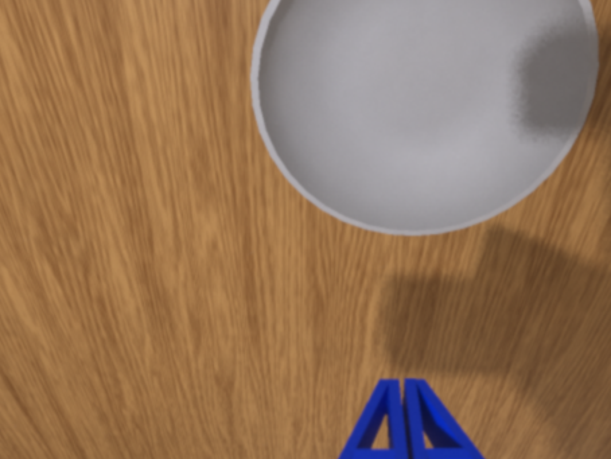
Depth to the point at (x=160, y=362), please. Somewhere near 389 mm.
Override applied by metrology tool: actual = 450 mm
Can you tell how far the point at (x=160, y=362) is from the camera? The depth is 450 mm.
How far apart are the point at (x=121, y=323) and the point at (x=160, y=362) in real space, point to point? It comes to 51 mm.
